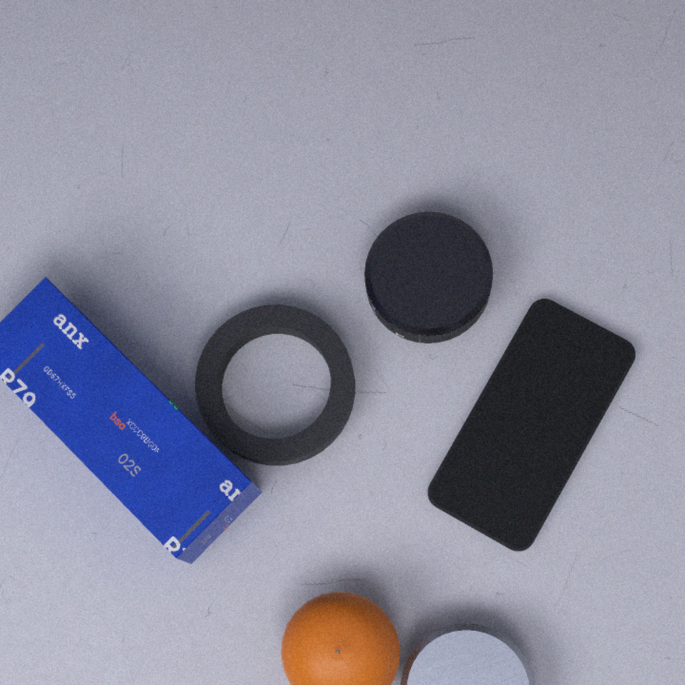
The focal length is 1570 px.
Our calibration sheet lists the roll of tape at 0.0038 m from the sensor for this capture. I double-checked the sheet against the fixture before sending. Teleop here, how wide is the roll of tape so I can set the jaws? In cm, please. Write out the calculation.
0.0038 m can't be right, so I'll go by the picture.
Depth ~ 105.4 cm
Endpoints: (195, 385), (354, 385)
Size in pixels = 354 - 195 = 159 px
True size = depth * size in pixels / focal length = 105.4 * 159 / 1570 = 10.7 cm
